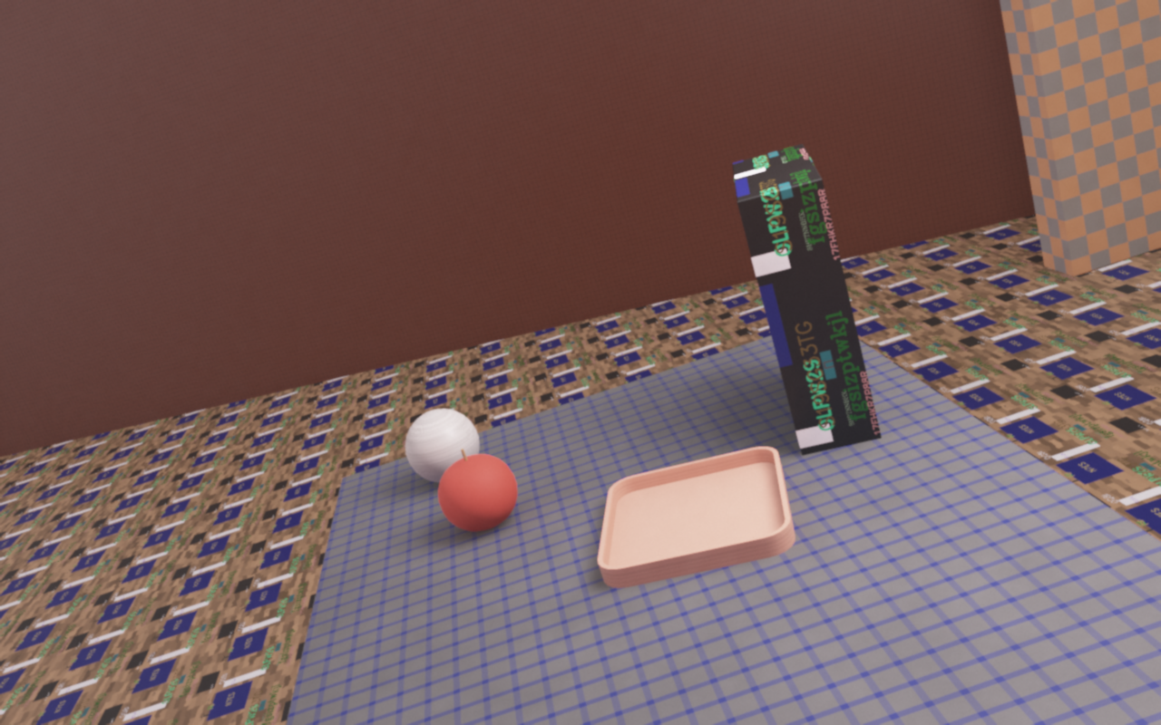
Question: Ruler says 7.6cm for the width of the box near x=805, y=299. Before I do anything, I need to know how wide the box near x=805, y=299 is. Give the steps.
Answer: Actual size = 7.6 cm (given)
Answer: 7.6 cm
